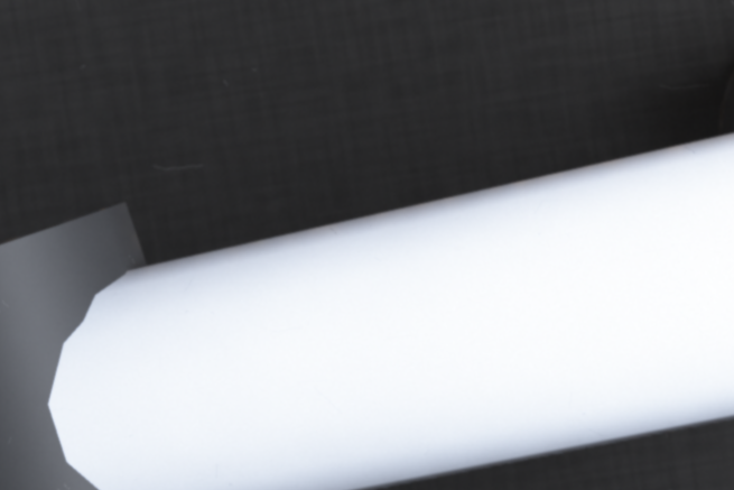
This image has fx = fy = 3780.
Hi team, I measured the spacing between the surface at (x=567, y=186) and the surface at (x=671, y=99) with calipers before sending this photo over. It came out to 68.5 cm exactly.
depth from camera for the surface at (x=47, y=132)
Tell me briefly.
That's 170 cm.
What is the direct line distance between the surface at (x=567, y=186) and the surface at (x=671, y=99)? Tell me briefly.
According to the information above, 68.5 cm.
